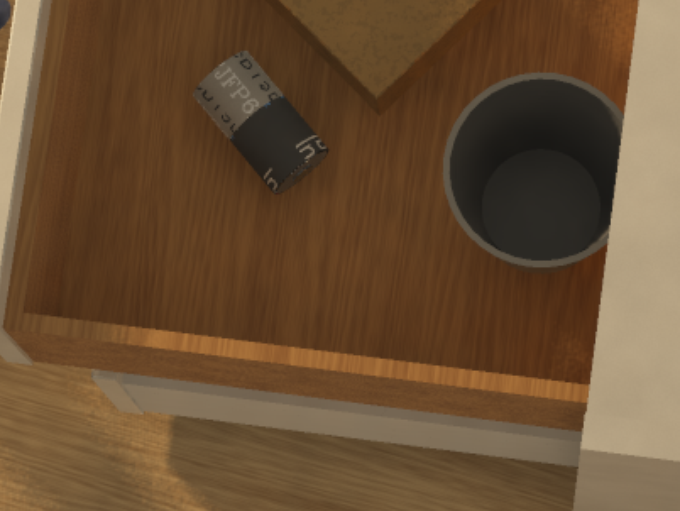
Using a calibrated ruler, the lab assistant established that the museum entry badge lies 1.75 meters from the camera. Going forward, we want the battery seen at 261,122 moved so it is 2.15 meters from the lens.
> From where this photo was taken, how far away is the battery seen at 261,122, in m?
around 1.84 meters
